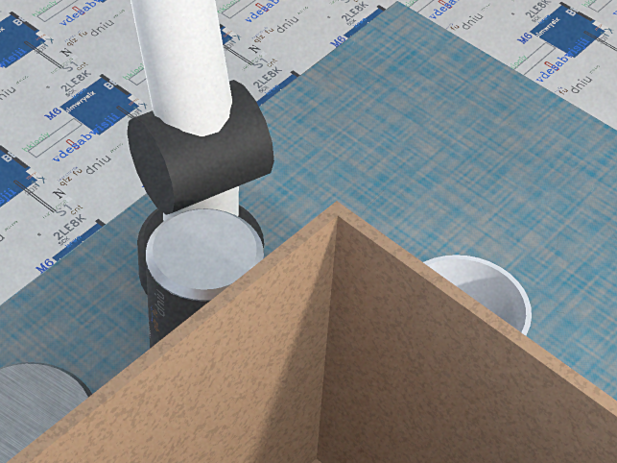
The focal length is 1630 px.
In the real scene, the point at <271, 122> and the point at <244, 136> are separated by 203mm, point to point.
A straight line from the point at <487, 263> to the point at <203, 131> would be 179mm long.
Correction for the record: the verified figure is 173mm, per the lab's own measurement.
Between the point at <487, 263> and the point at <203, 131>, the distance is 173mm.
